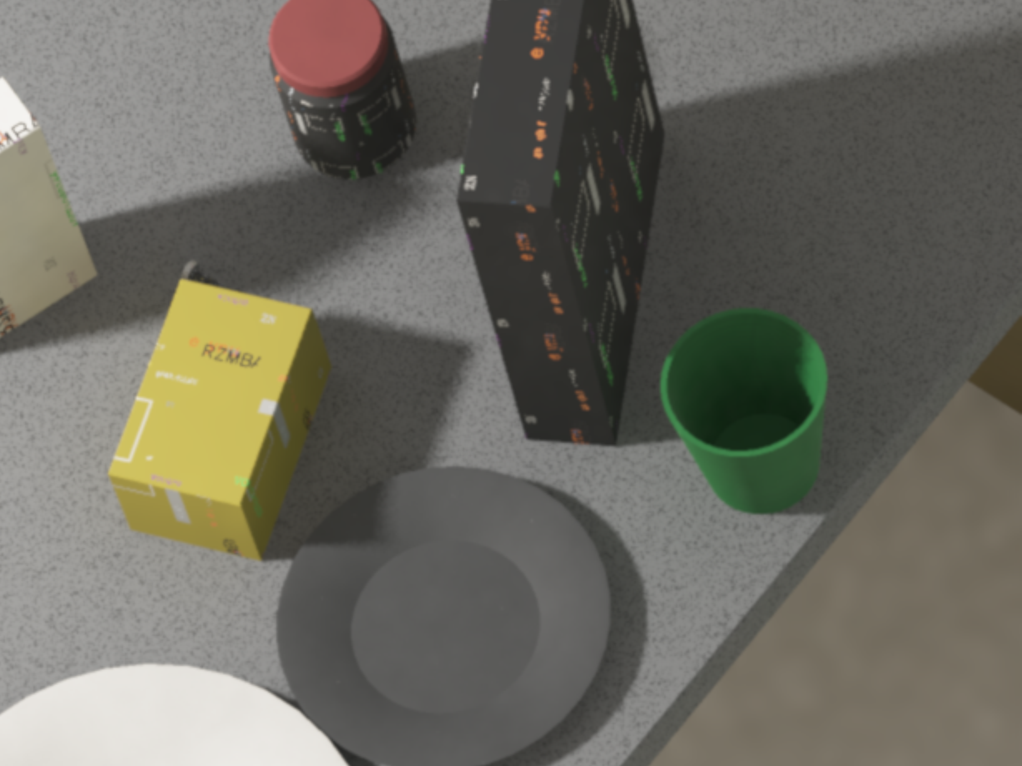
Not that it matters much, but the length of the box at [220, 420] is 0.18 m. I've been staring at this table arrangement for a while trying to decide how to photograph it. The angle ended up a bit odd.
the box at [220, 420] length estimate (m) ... 0.18
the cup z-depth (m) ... 5.26
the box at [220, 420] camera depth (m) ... 5.25
